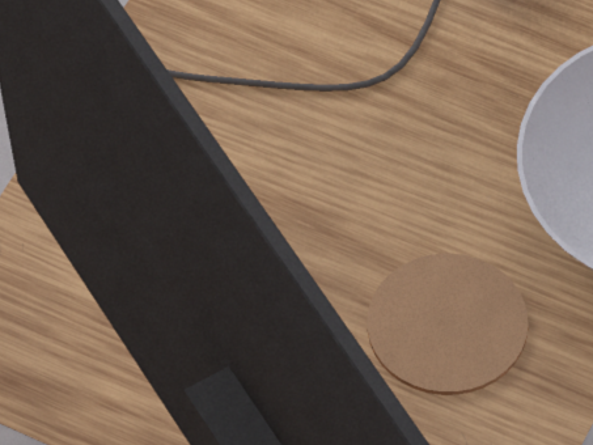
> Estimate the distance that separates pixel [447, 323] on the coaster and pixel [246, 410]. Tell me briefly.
Approximately 0.36 m.
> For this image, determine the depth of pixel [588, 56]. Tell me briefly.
Looks like 2.03 m.
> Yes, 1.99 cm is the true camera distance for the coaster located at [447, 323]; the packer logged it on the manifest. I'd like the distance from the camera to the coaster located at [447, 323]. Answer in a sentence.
Roughly 1.99 m. The 1.99 cm figure must have the wrong number or unit.
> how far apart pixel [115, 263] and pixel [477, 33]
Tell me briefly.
Close to 0.4 m.
